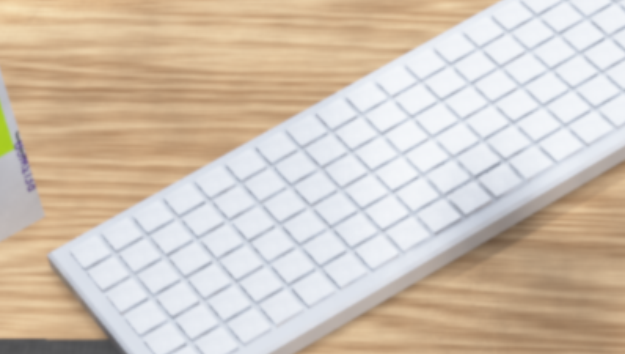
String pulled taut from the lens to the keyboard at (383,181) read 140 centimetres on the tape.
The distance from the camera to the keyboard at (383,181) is 140 centimetres.
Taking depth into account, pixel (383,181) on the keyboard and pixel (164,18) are 22 centimetres apart.
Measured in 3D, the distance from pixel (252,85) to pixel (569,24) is 18 centimetres.
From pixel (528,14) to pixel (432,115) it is 9 centimetres.
